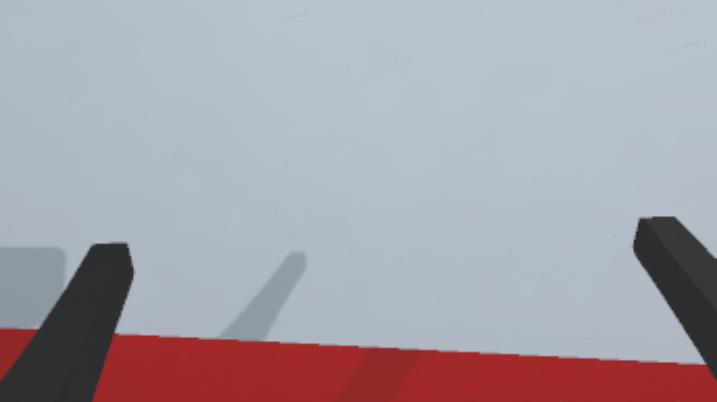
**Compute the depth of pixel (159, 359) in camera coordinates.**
around 146.7 centimetres

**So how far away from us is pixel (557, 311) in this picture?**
around 32 centimetres

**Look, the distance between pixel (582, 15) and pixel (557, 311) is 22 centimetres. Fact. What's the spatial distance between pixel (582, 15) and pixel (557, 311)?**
22 centimetres

